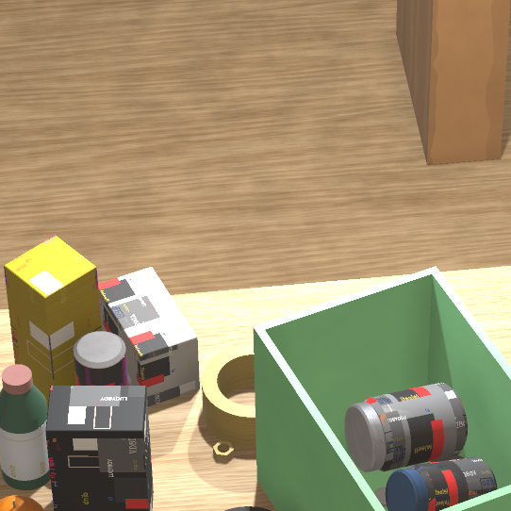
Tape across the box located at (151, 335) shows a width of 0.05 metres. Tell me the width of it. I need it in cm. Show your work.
Actual span = 5.0 cm (as stated)
So the width is 5.0 cm.
